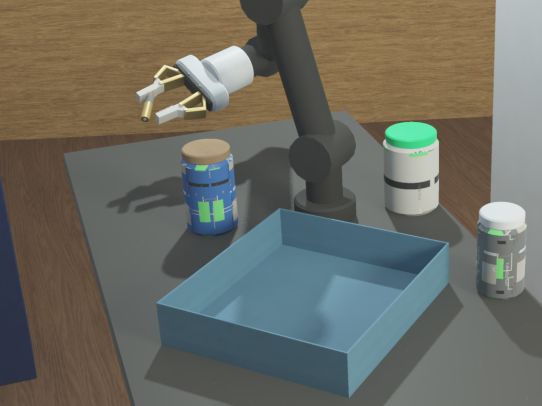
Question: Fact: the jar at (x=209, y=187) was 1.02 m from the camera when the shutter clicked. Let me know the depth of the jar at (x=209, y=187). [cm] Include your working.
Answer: Distance from the camera ≈ 102.0 cm (from the question)
There's nothing to calculate: the depth is 102.0 cm.
